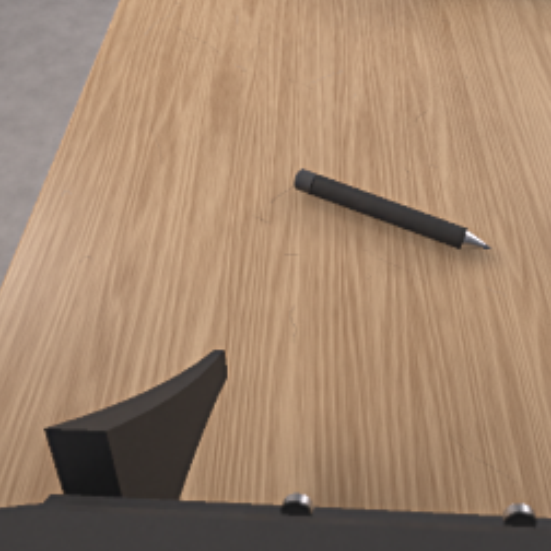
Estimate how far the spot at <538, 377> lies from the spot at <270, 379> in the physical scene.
Roughly 0.094 meters
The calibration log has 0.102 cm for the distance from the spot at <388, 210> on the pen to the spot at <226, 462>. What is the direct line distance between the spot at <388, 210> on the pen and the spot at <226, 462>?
It looks closer to 0.102 meters, so I'd double-check that 0.102 cm.
